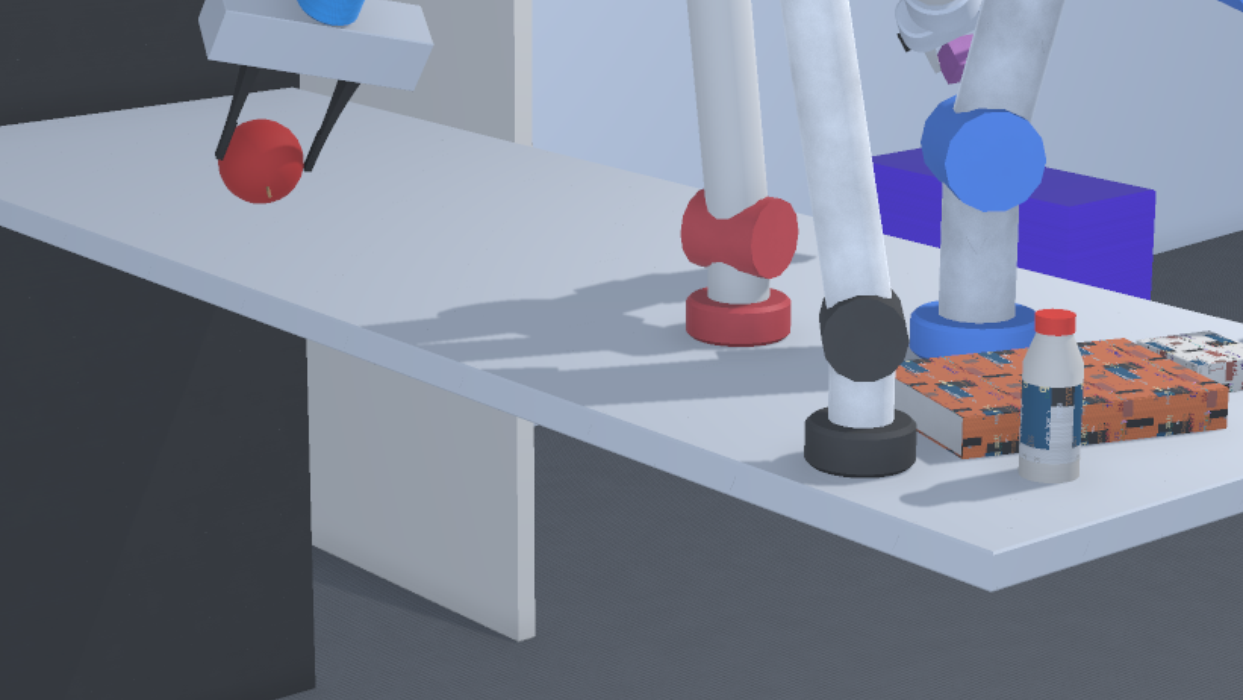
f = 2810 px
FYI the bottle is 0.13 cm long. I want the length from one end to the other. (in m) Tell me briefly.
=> Roughly 0.13 meters. The 0.13 cm figure must have the wrong number or unit.
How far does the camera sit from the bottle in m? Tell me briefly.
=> That's 2.07 meters.
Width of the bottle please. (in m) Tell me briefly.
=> That'd be about 0.04 meters.
